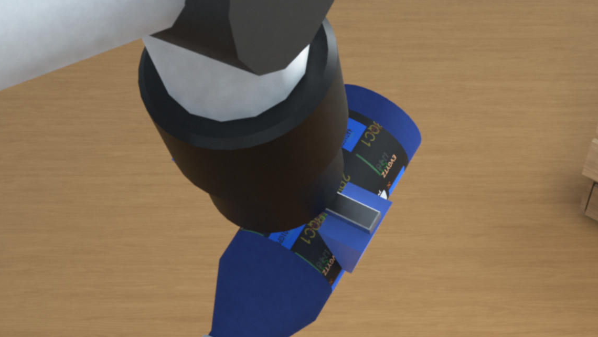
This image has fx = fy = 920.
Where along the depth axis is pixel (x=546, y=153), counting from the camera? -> Approximately 223.1 centimetres.
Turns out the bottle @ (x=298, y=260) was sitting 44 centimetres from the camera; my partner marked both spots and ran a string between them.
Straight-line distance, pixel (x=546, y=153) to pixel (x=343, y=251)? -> Straight line: 188.8 centimetres.
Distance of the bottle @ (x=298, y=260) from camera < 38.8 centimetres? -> No
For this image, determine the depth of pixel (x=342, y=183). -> The depth is 45.5 centimetres.
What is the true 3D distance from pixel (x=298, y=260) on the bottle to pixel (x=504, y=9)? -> I get 235.9 centimetres.
